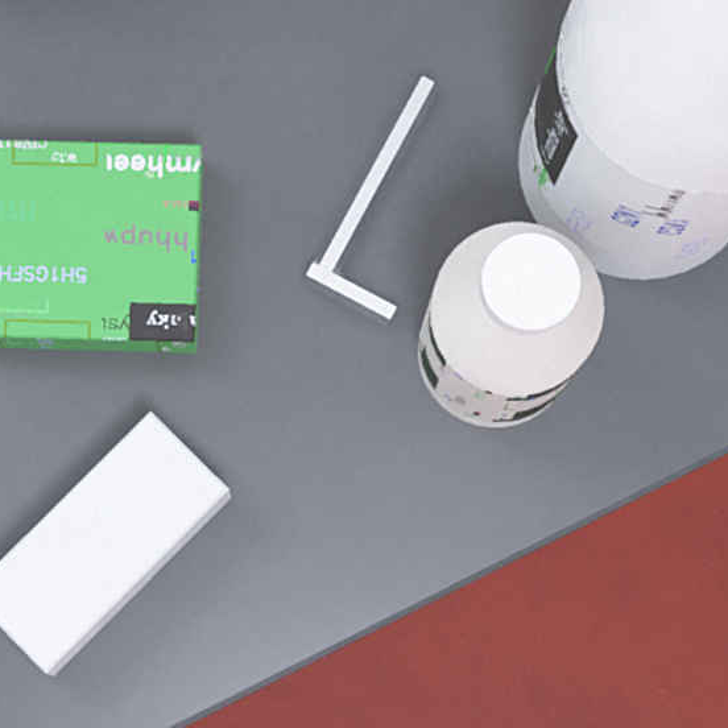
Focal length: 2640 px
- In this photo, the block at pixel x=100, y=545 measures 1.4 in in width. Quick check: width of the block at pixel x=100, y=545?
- 1.4 in.
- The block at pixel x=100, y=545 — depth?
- Roughly 31.5 in.
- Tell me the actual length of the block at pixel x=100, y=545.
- Roughly 3.1 in.
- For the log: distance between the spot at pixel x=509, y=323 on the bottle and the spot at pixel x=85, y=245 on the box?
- Roughly 6.6 in.
